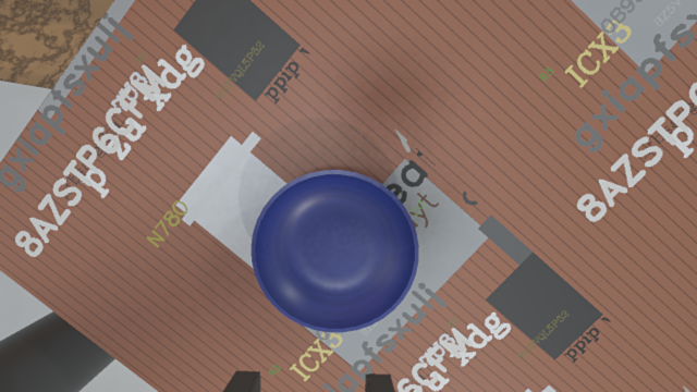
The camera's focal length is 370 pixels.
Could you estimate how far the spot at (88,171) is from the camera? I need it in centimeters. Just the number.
29.1
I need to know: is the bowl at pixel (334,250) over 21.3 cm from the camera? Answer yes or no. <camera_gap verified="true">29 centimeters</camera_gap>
yes
